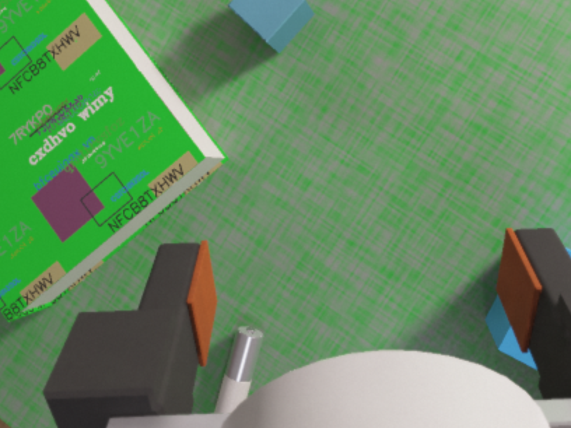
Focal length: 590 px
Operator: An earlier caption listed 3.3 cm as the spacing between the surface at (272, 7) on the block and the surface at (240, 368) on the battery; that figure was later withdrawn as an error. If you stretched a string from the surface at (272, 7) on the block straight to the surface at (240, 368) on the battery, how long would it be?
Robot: The distance is about 18 cm.
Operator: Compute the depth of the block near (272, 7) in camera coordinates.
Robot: Its depth is about 27.5 cm.
